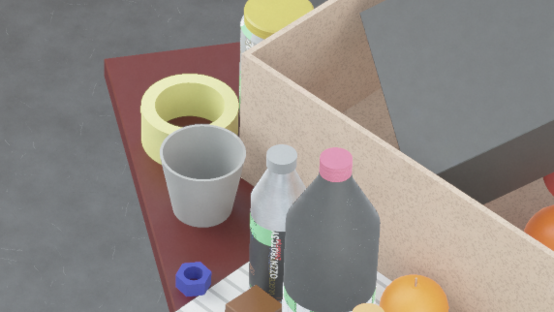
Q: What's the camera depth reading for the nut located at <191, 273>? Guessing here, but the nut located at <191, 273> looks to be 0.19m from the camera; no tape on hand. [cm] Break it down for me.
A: Physical size ≈ 3.6 cm
Endpoints: (175, 279), (210, 279)
Size in pixels = 210 - 175 = 35 px
Focal length ≈ 2690 px
Distance = focal length * physical size / size in pixels = 2690 * 3.6 / 35 = 276.7 cm
